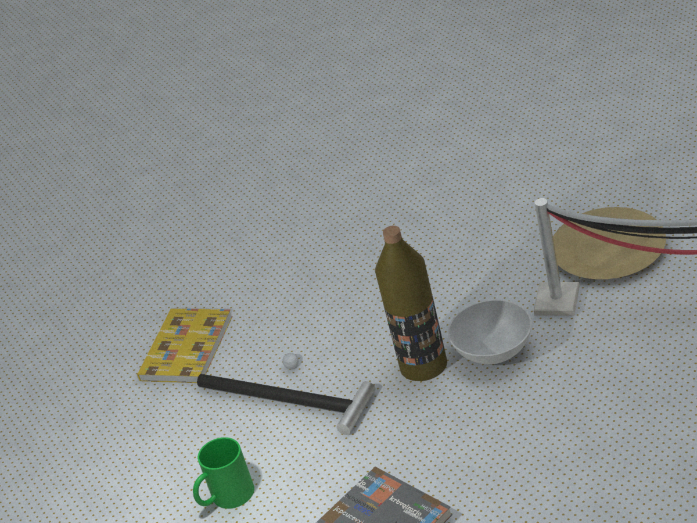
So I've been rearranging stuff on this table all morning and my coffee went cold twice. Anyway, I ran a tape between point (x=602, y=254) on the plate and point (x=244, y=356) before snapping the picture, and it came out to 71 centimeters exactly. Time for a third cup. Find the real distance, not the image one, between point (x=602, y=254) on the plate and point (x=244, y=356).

71 centimeters.

